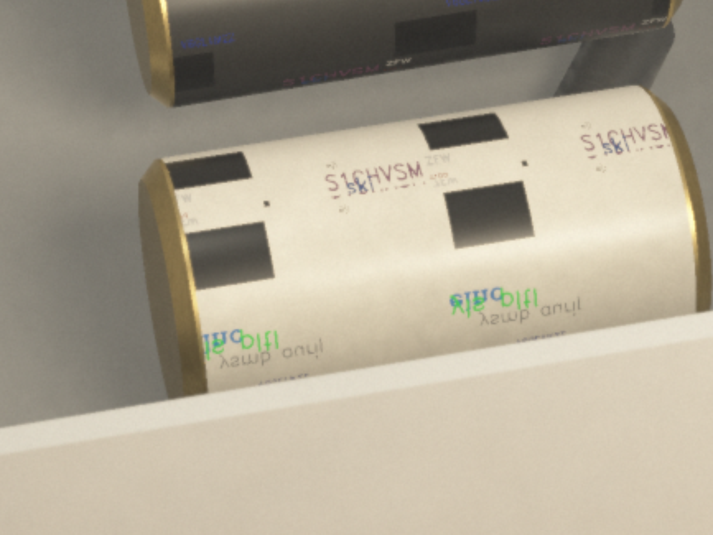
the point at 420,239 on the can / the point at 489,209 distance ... 1.7 cm
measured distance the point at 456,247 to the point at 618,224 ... 3.7 cm
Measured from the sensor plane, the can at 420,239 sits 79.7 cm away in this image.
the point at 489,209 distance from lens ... 80.1 cm
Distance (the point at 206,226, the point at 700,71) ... 20.3 cm
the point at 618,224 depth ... 80.4 cm
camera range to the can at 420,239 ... 79.7 cm
